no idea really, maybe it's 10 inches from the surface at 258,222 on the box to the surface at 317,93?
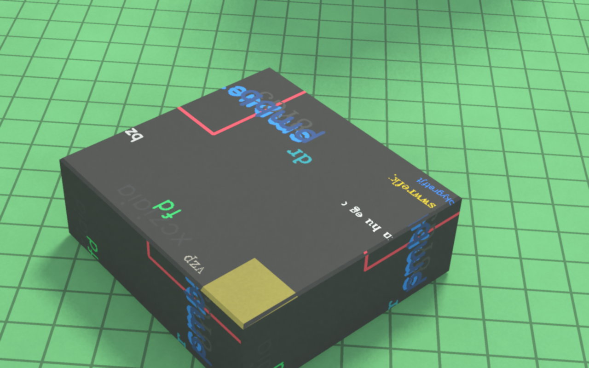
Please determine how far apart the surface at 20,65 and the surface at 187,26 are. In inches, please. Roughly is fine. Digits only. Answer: 3
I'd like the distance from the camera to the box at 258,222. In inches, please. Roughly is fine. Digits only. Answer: 11
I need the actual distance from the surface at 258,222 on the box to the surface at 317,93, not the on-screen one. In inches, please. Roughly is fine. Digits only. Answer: 4
